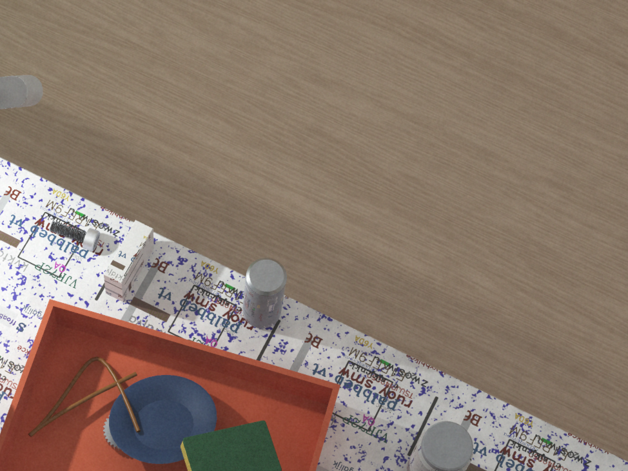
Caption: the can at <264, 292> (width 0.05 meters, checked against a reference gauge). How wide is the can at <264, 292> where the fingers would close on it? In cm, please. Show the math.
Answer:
True size = 5.0 cm (from the question)
Answer: 5.0 cm
